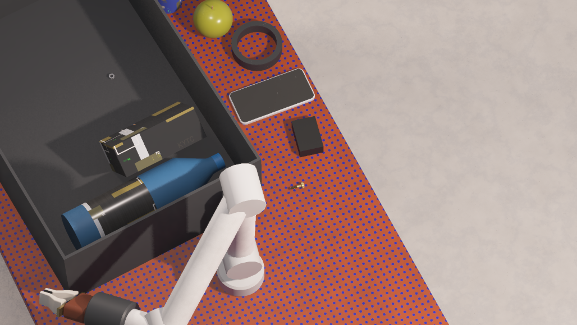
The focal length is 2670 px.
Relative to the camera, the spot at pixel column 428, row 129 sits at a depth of 5.75 meters.
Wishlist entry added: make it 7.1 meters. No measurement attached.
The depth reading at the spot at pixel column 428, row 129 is 5.75 meters.
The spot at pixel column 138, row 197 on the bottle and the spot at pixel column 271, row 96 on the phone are 0.36 meters apart.
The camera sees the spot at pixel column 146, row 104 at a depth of 5.03 meters.
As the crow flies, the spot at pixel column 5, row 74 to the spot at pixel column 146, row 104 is 0.28 meters.
